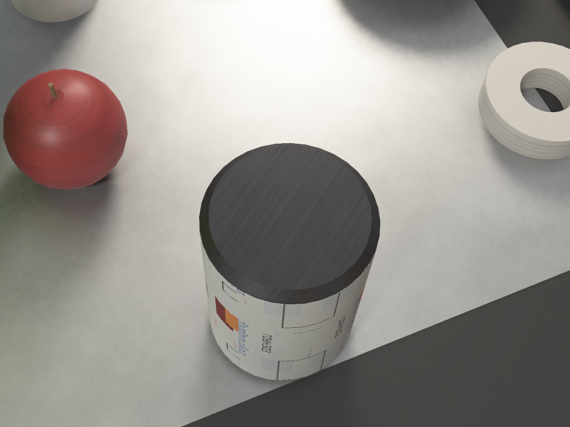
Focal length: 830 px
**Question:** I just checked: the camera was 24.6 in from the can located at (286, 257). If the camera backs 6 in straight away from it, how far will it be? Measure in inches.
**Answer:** 30.6 in.

